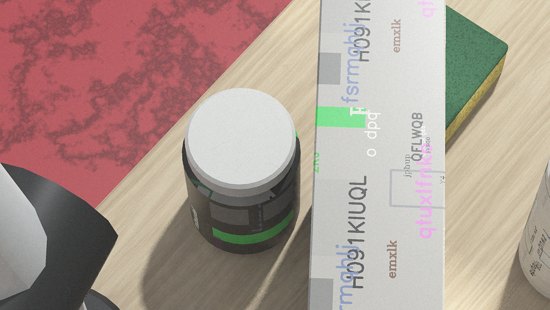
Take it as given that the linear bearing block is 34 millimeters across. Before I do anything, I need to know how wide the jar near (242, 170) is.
About 64 millimeters
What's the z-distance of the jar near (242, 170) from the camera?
About 866 millimeters
